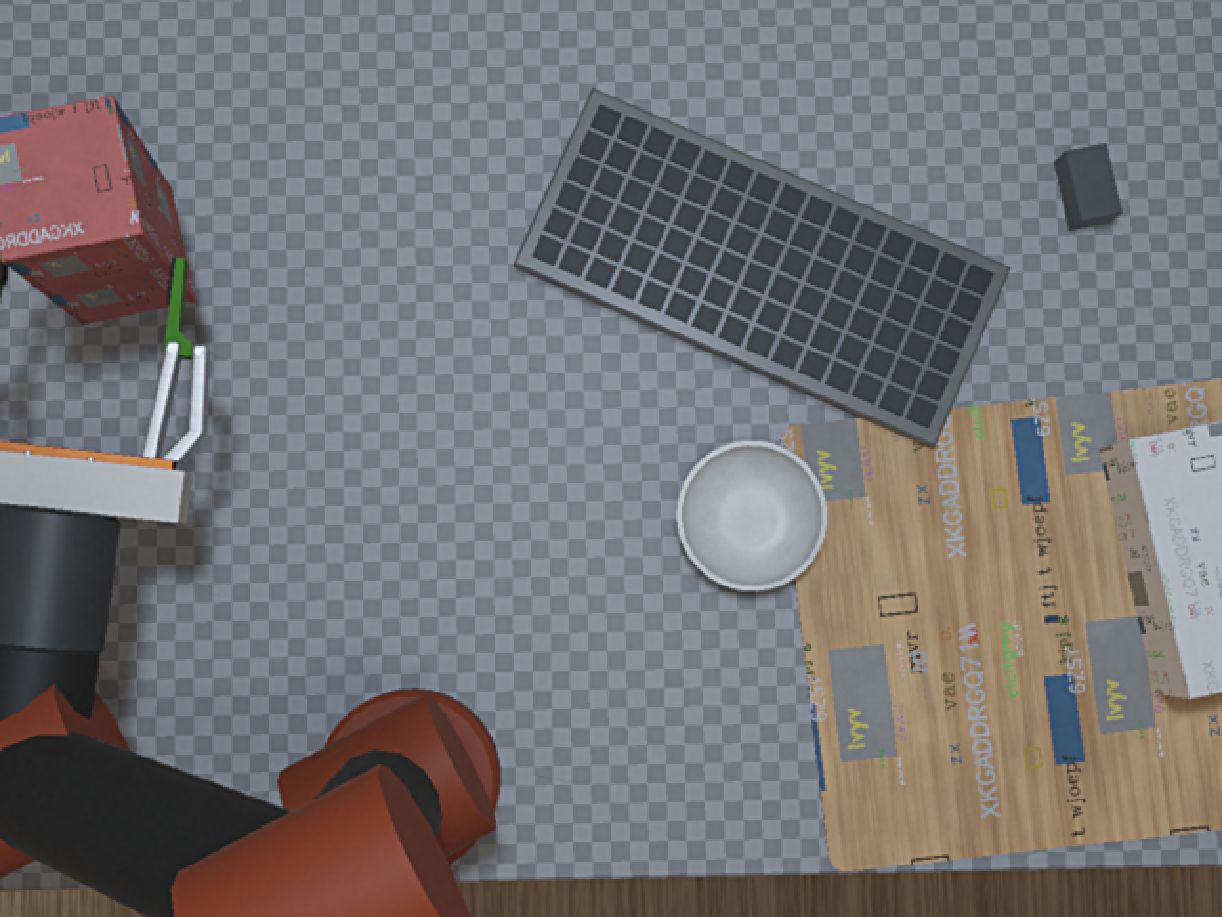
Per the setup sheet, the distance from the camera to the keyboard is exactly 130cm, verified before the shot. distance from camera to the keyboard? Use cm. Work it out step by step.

Depth ≈ 130.0 cm (given)
Answer: 130.0 cm
